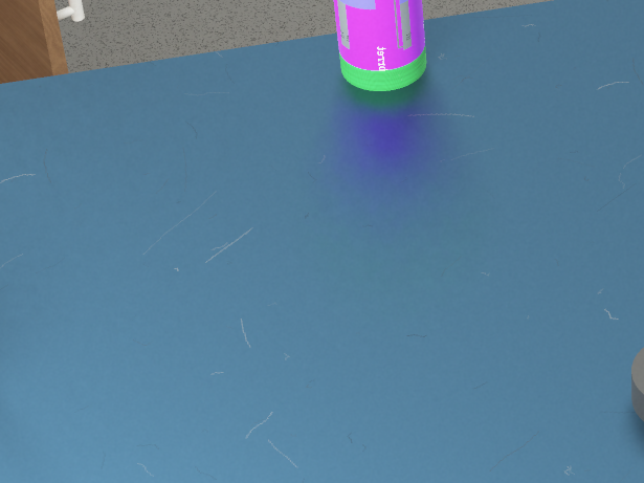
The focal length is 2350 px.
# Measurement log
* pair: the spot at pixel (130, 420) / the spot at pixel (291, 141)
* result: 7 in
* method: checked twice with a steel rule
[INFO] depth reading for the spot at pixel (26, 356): 38 in
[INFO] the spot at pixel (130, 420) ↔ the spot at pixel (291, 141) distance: 7 in
